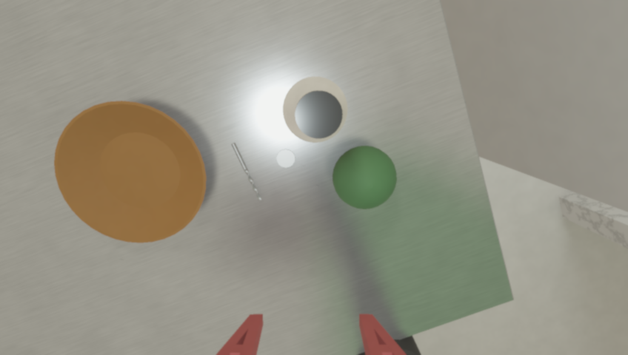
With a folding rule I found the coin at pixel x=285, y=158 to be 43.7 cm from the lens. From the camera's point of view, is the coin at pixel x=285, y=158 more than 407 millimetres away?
Yes.

